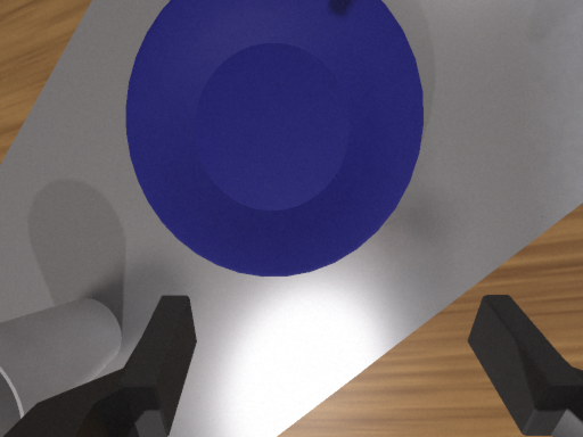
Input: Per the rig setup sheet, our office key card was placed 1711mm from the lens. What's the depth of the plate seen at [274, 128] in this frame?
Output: About 217mm.
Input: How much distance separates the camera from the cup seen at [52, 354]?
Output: 221mm or so.
